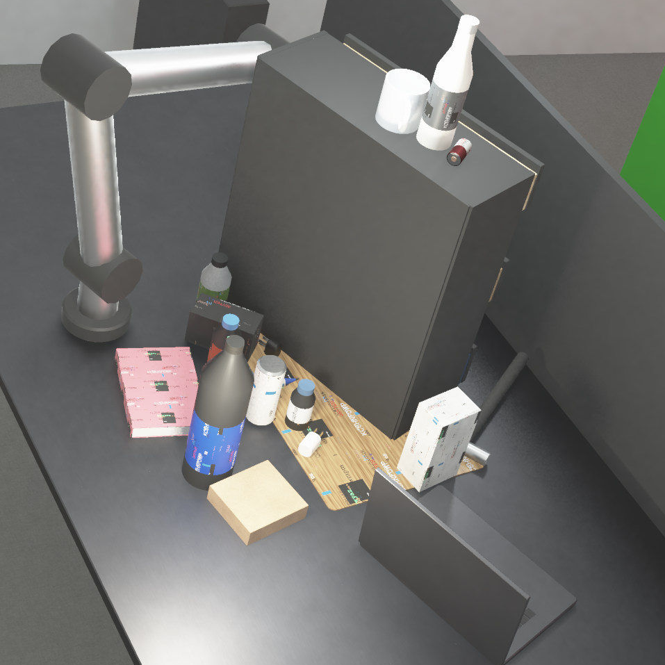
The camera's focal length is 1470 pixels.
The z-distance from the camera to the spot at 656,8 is 5.8 m.
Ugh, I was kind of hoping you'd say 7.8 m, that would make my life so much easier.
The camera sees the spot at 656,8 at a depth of 5.8 m.
